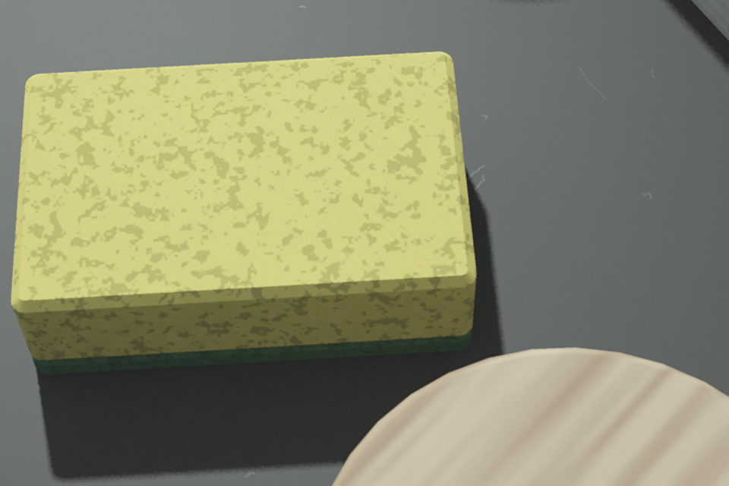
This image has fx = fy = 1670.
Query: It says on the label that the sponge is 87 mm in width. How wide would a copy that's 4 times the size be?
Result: 348 mm
